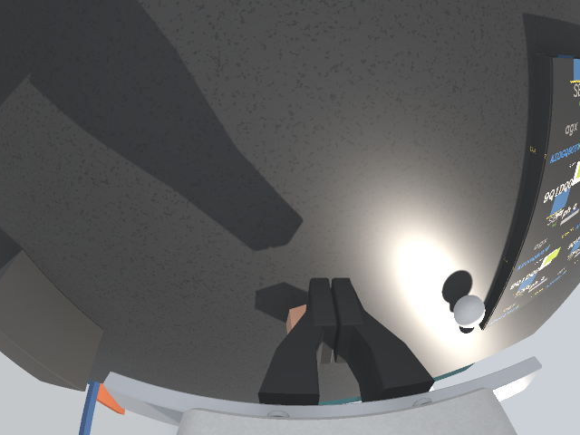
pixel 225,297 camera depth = 12 cm
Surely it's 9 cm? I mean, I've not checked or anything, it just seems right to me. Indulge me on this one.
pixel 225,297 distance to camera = 12 cm
